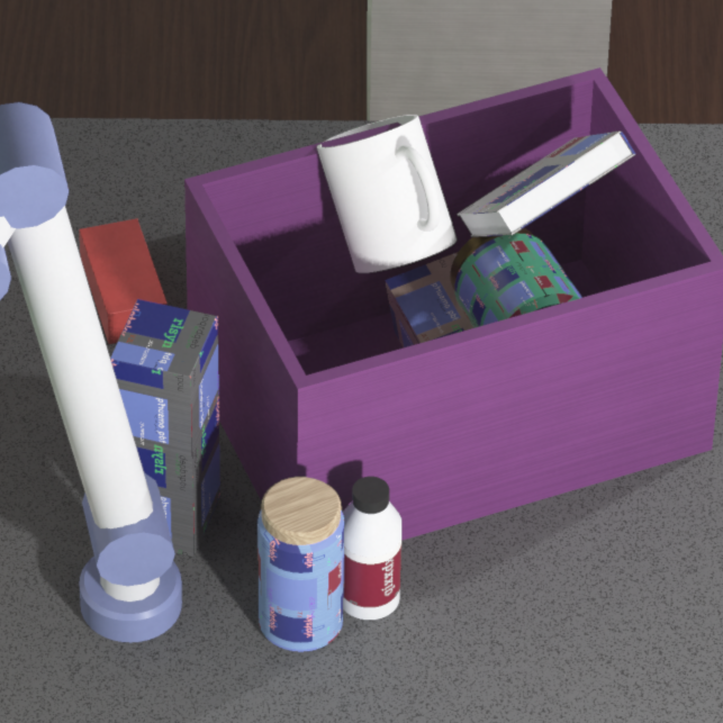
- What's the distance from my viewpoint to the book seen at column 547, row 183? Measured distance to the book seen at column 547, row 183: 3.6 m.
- 3.6 m
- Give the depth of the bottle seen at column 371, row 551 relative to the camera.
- Around 3.61 m
